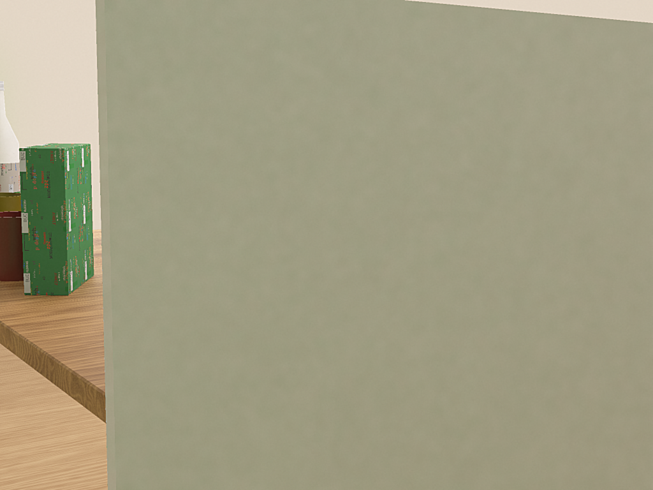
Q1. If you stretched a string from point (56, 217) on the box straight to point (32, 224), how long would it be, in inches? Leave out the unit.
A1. 1.3

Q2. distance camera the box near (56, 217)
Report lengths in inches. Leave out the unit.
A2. 50.3

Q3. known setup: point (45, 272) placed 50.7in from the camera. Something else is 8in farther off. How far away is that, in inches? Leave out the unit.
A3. 58.7

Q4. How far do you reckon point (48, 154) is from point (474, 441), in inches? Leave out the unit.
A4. 26.5

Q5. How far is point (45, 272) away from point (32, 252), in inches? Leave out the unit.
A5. 1.3

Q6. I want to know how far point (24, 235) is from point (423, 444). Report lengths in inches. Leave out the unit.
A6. 24.4

